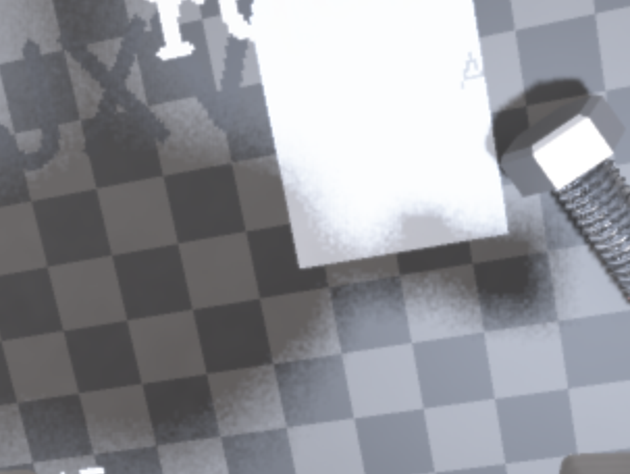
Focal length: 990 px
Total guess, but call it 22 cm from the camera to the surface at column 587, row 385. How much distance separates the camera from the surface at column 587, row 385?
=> I'd estimate 20.9 cm.
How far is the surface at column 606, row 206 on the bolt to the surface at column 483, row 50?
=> About 3.8 cm, straight-line.
